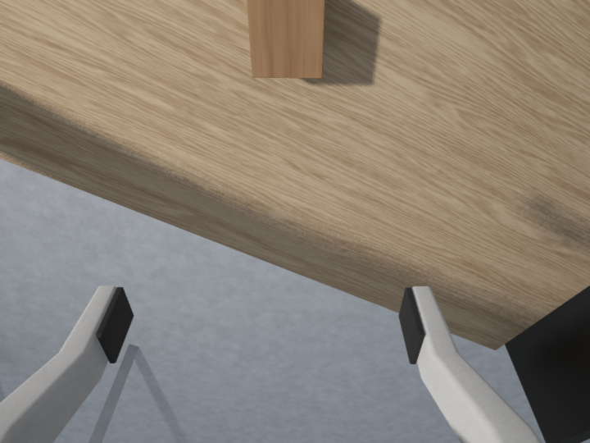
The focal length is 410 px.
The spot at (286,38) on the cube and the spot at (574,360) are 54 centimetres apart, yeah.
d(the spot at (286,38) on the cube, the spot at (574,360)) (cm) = 54
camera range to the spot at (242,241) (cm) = 48.5
